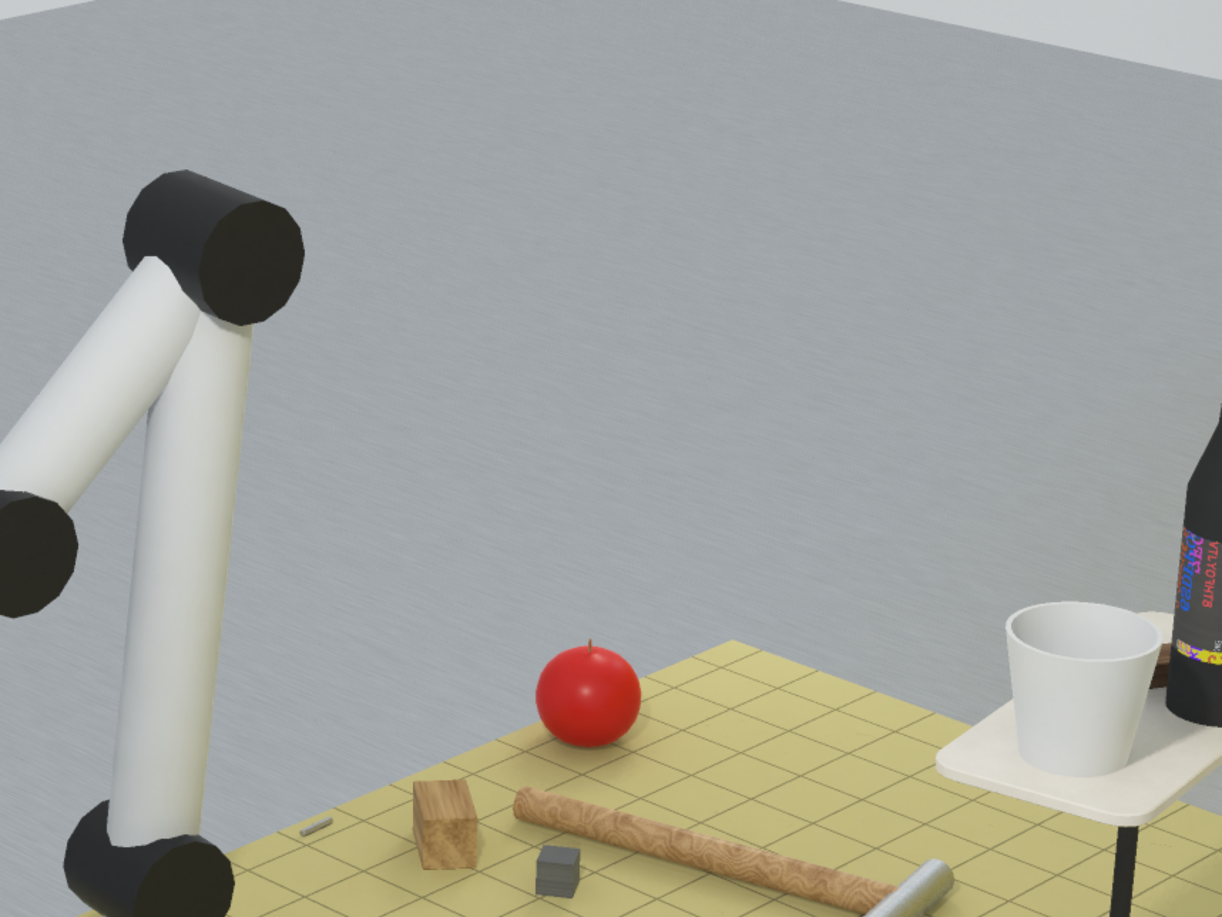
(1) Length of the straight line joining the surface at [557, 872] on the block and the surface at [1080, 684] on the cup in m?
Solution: about 0.58 m
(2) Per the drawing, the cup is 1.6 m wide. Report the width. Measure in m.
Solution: About 0.07 m, going by the photo. Is 1.6 m a typo?
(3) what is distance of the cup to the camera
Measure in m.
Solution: about 2.03 m
